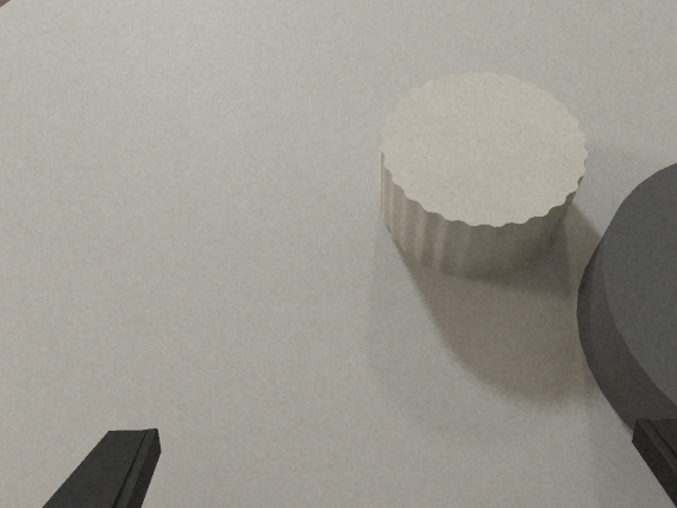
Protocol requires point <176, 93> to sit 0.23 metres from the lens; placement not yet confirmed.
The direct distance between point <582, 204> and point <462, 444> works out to 0.07 metres.
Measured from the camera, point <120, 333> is 0.14 metres away.
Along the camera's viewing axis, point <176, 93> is 0.18 metres out.
